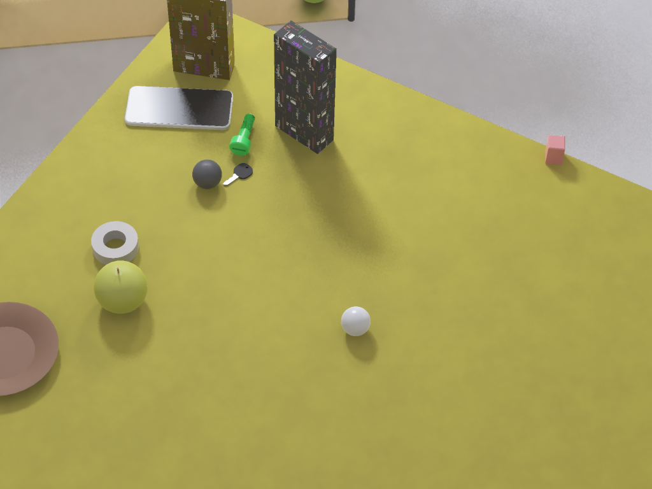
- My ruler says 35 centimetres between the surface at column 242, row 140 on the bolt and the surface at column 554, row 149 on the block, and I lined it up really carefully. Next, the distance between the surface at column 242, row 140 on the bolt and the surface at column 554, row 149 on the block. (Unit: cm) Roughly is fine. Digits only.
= 35
